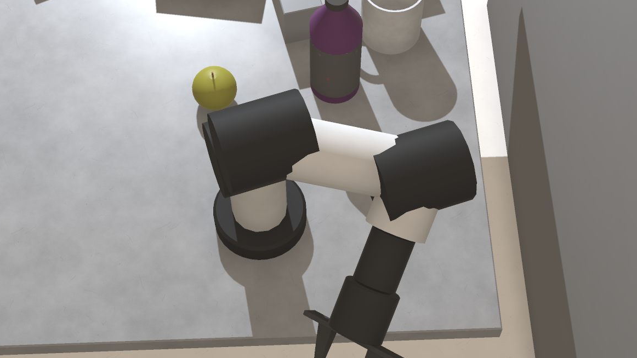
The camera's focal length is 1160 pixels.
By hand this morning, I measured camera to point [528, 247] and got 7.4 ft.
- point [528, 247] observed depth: 7.4 ft
